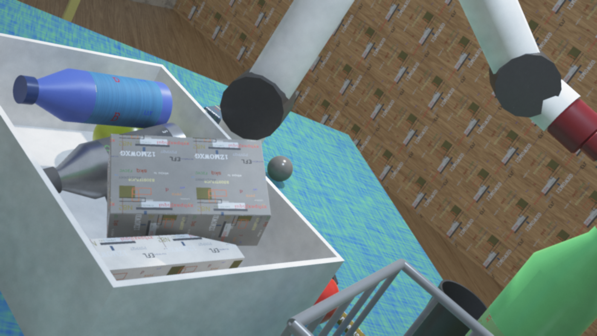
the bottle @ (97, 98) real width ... 6 centimeters
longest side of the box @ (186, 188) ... 15 centimeters
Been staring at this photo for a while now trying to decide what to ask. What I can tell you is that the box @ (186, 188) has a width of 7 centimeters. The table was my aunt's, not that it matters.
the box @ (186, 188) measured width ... 7 centimeters
